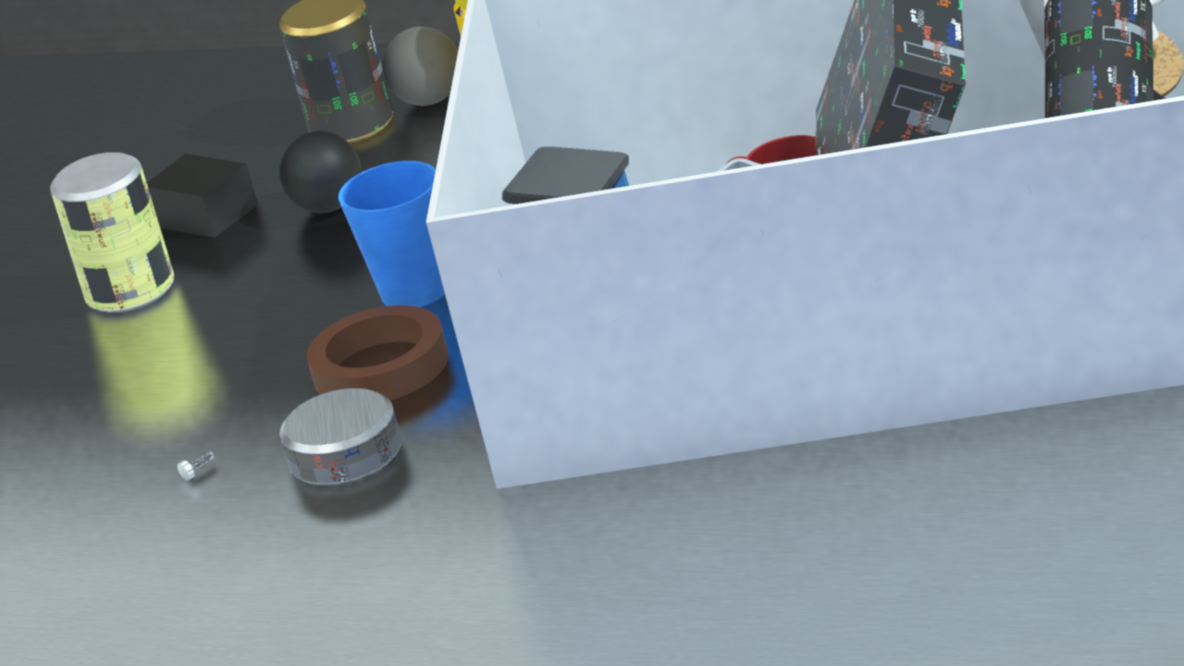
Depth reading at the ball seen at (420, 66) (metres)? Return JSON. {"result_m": 3.48}
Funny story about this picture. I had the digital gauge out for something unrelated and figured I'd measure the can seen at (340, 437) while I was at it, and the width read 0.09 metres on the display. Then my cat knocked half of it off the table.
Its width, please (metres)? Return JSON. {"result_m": 0.09}
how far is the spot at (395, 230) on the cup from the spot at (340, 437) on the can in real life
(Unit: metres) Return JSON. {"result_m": 0.25}
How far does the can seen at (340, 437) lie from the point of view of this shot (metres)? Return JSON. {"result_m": 3.22}
